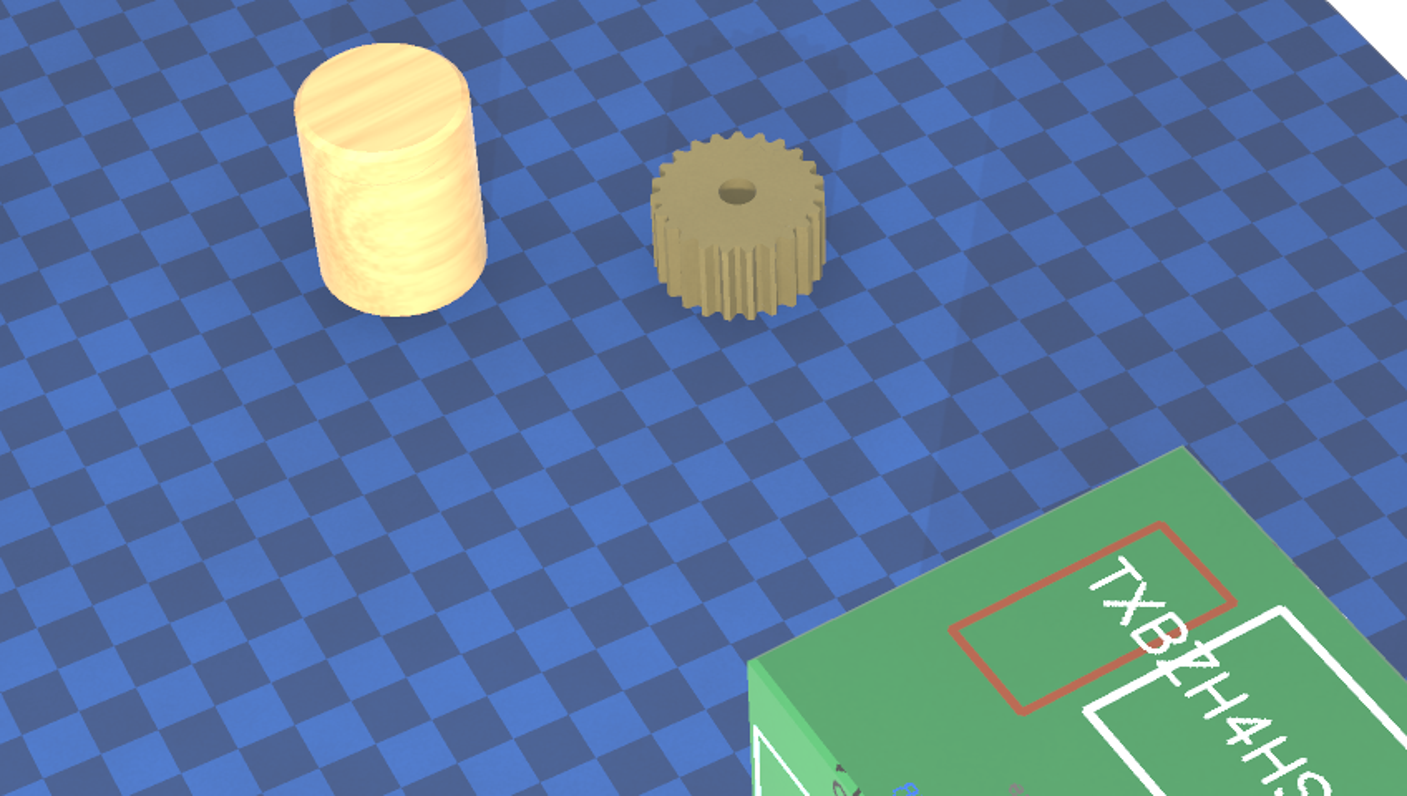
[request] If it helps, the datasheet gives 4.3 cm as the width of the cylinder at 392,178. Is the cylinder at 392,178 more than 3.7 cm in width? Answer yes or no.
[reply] Yes.
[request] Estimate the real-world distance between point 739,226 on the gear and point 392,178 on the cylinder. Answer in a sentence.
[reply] Point 739,226 on the gear and point 392,178 on the cylinder are 8.9 cm apart.
